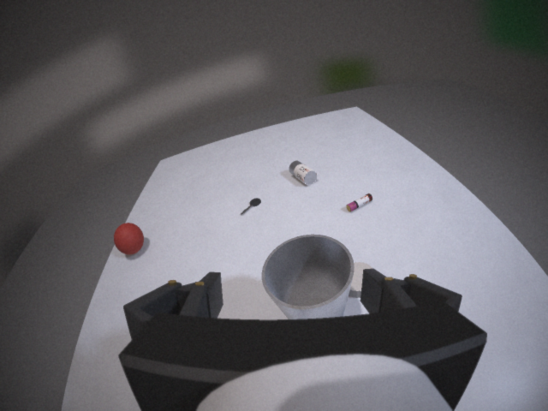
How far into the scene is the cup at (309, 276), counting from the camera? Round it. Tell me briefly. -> The camera is 28cm from the cup at (309, 276).
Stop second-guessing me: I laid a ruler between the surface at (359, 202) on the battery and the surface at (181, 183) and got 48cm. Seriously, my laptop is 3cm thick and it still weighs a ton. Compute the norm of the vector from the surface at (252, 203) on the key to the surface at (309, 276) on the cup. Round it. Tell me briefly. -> I get 25cm.
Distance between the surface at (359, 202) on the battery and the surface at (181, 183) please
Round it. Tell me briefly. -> That's given as 48cm.
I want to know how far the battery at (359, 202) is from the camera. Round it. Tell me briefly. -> The depth is 41cm.
